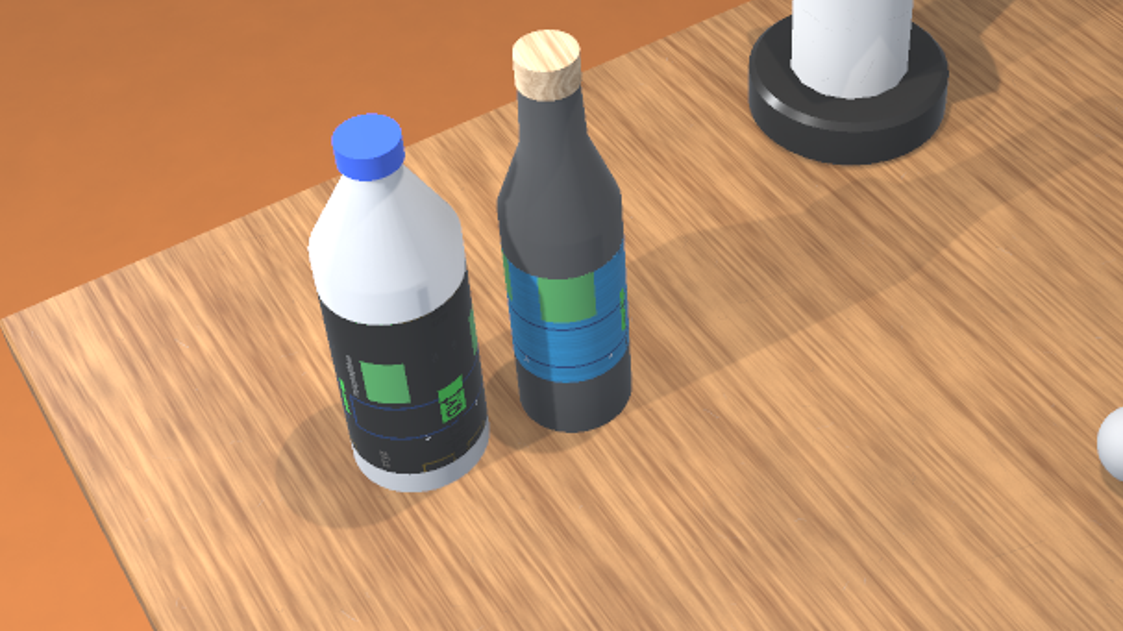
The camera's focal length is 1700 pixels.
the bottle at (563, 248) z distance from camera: 798 millimeters
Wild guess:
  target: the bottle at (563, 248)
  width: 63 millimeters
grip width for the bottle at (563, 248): 57 millimeters
